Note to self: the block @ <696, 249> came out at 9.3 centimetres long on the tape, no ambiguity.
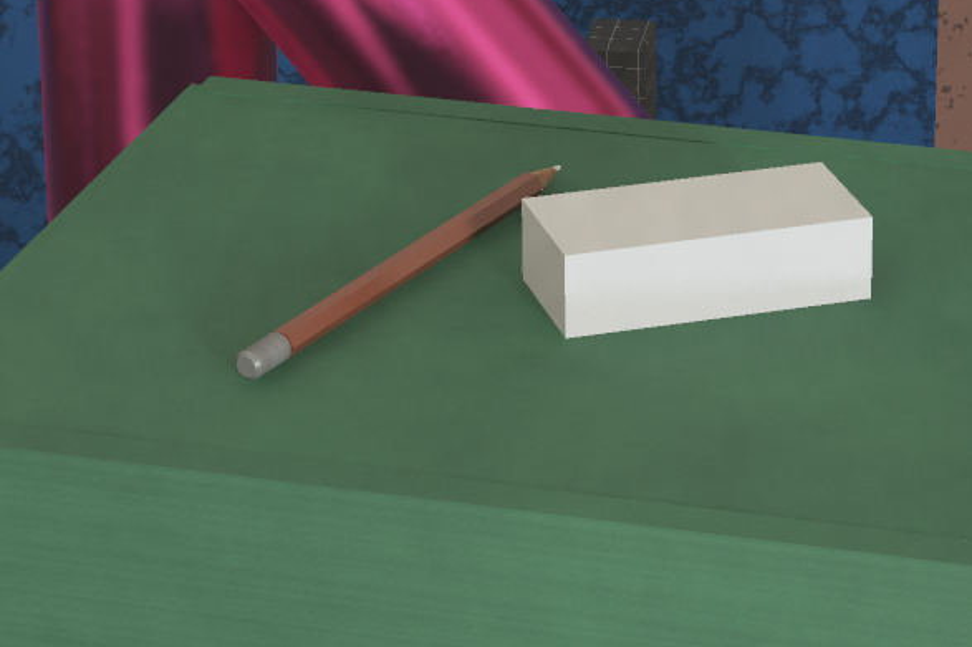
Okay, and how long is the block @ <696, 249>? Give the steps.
Actual size ≈ 9.3 cm (as stated)
There's nothing to calculate: the length is 9.3 cm.
